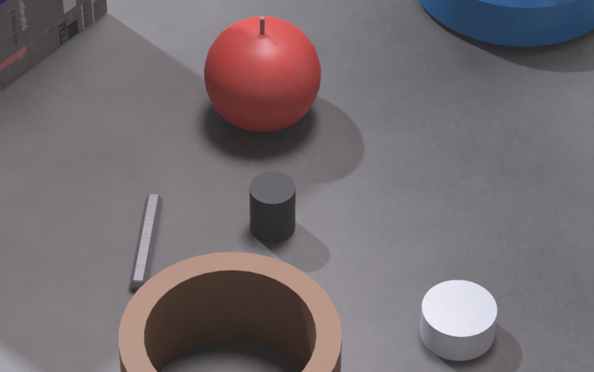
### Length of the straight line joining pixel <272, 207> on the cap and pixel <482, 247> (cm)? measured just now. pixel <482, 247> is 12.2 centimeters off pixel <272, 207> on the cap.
You said it's 12.2 centimeters.

